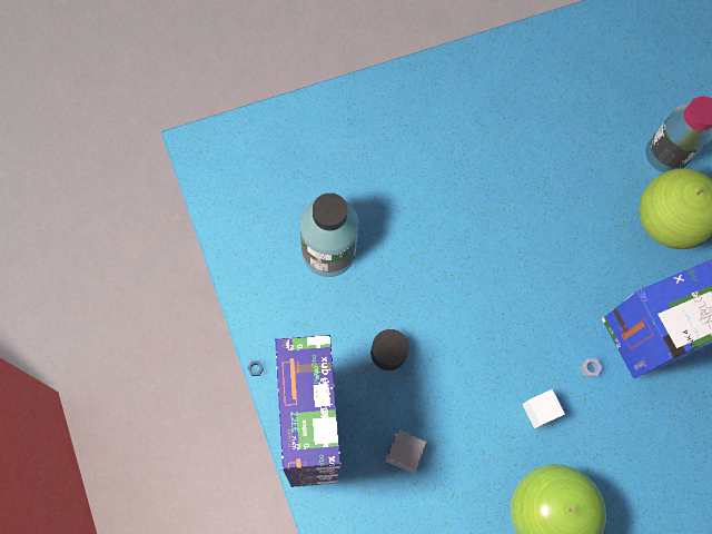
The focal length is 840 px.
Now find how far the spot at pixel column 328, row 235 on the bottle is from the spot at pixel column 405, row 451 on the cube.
~7.9 inches

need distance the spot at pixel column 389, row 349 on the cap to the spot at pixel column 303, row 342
~7.1 inches

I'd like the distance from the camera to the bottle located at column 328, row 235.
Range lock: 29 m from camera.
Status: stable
That 29 m doesn't fit this picture. I'd estimate 28.6 inches.

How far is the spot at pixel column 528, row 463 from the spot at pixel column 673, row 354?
~6.4 inches

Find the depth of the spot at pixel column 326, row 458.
~22.6 inches

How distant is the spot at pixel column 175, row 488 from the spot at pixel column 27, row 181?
~28 inches

